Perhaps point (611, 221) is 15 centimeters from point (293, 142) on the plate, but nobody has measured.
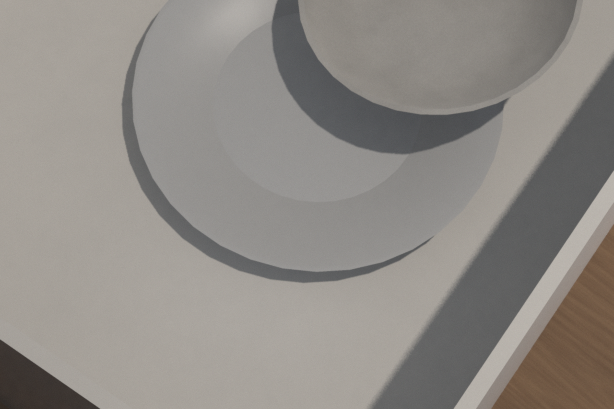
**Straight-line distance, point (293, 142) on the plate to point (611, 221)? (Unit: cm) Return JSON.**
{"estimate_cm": 17.2}

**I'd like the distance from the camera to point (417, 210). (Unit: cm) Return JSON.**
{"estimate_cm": 86.4}

